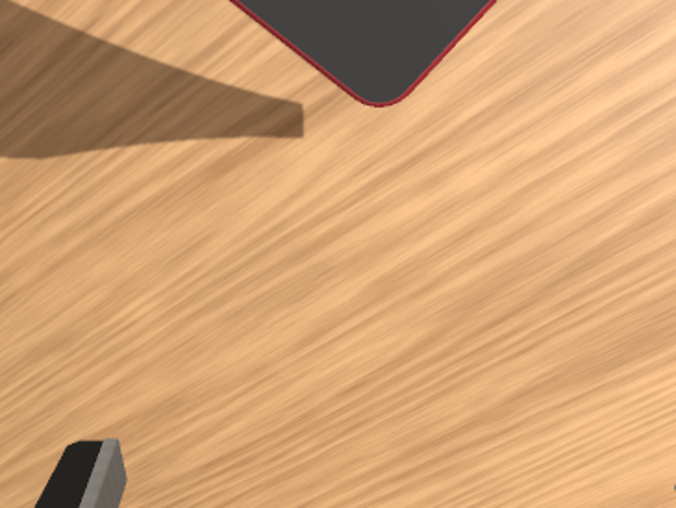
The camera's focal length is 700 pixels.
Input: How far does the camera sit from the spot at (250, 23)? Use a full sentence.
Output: The distance between the lens and the spot at (250, 23) is 18.1 cm.
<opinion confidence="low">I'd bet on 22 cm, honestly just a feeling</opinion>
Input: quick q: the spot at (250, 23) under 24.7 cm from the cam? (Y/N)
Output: Y
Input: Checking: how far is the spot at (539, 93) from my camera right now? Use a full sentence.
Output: The z-distance from the camera to the spot at (539, 93) is 18.8 cm.
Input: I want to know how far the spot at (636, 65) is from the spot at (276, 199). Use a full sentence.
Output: The direct distance between the spot at (636, 65) and the spot at (276, 199) works out to 10.7 cm.
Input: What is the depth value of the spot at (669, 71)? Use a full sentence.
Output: The depth of the spot at (669, 71) is 18.3 cm.
